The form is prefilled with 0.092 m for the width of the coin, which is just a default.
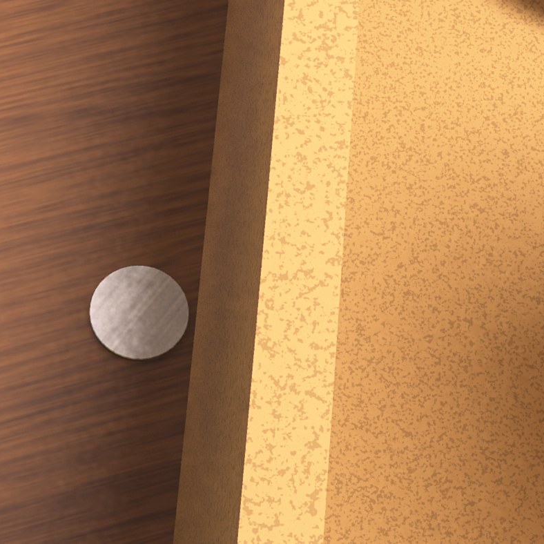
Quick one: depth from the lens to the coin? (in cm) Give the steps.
Actual span ≈ 2.4 cm
Edge pixels: (89, 313), (188, 313)
Span in pixels = 188 − 89 = 99 px
Focal length ≈ 1550 px
Depth = focal length × actual span ÷ span in pixels = 1550 × 2.4 ÷ 99 = 37.6 cm
